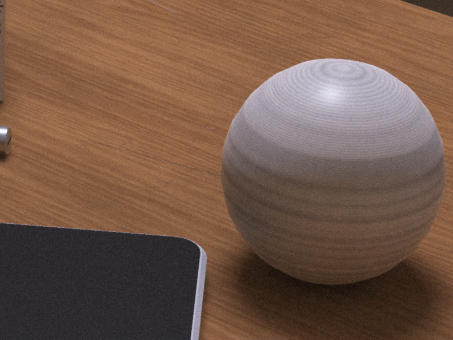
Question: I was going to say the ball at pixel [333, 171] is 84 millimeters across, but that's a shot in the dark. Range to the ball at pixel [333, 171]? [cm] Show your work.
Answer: Actual span ≈ 6.4 cm
Opposite edges: (221, 172), (445, 172)
Span in pixels = 445 - 221 = 224 px
Focal length ≈ 1800 px
Distance = focal length * actual span / span in pixels = 1800 * 6.4 / 224 = 51.4 cm
